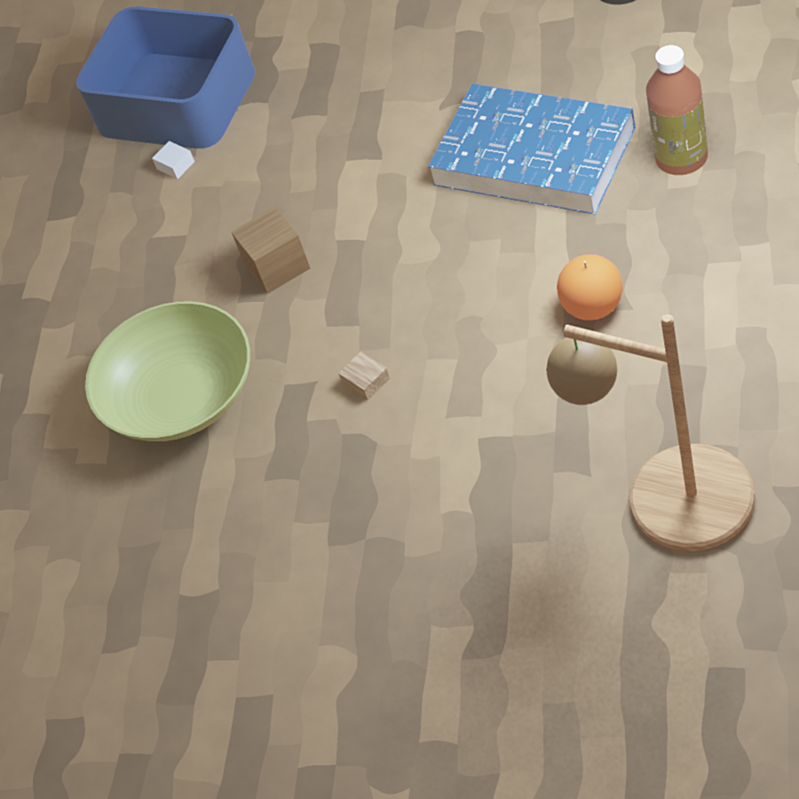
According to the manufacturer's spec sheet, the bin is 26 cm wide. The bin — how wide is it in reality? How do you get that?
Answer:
Actual size = 26.0 cm, as given
Answer: 26.0 cm
